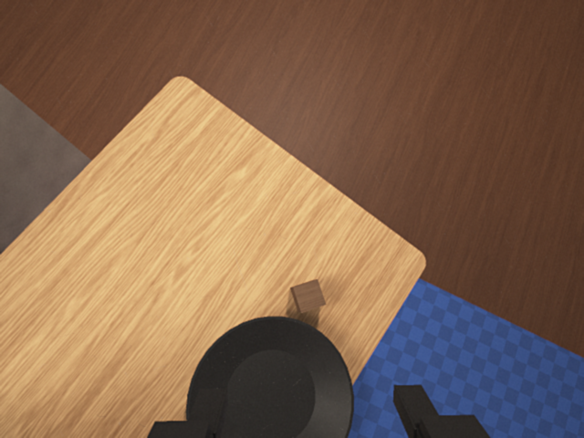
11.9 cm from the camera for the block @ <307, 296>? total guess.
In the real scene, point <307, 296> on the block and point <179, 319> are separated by 14.1 cm, point to point.
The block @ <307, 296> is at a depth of 37.4 cm.
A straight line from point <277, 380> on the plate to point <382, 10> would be 138.2 cm long.
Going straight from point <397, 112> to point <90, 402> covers 118.9 cm.
